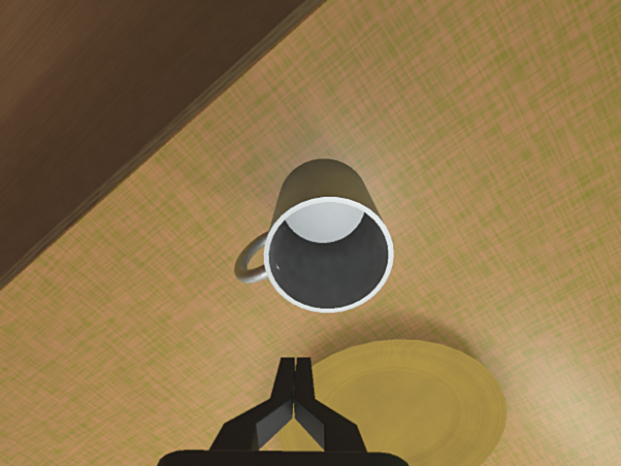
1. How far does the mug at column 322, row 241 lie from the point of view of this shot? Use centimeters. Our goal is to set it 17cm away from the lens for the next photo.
33.2cm
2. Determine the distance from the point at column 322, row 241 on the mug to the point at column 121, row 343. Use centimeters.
25.1cm
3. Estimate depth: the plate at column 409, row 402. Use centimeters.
41.5cm
